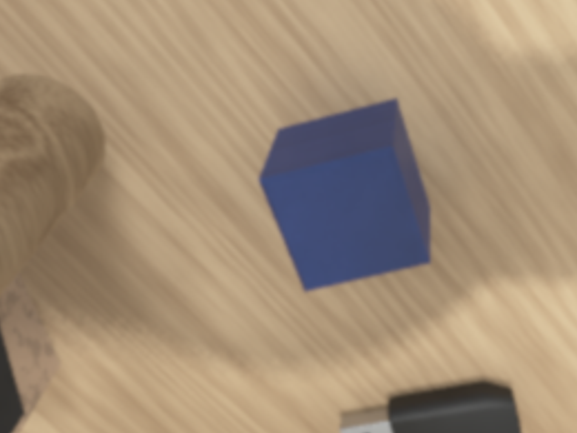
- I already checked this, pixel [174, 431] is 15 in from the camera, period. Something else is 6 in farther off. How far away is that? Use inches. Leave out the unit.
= 21
